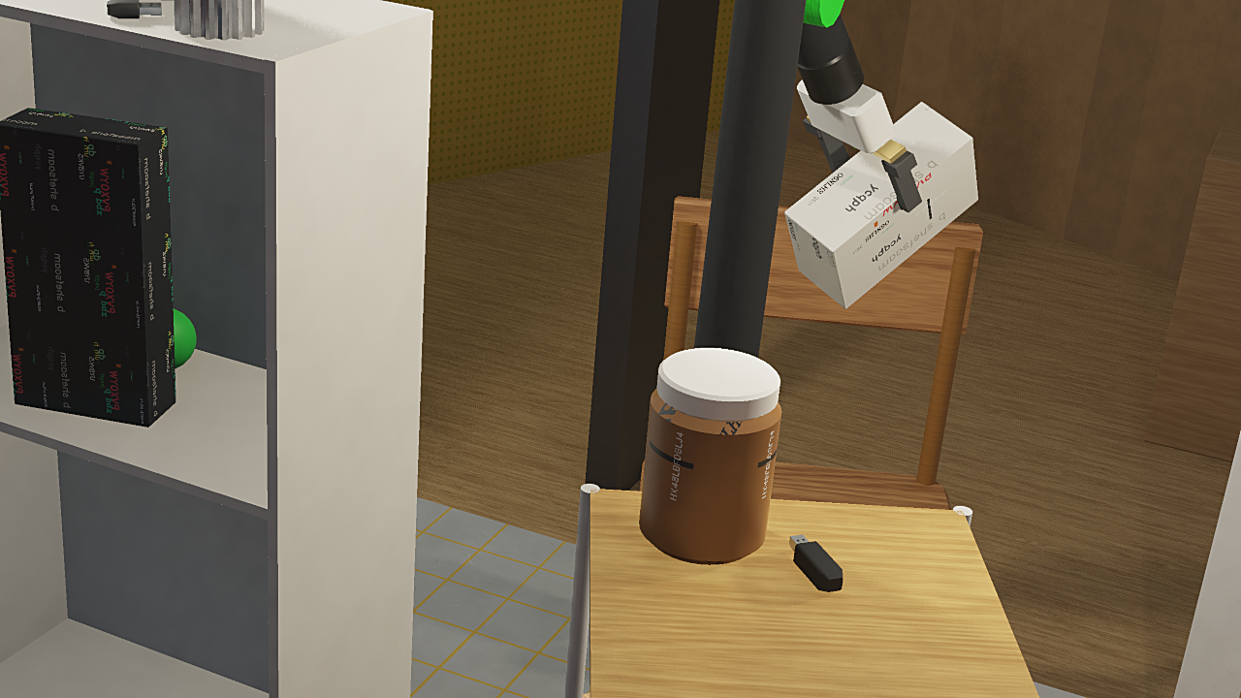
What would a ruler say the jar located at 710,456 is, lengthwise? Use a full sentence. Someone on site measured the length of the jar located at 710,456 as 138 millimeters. The overall length of the jar located at 710,456 works out to 138 millimeters.
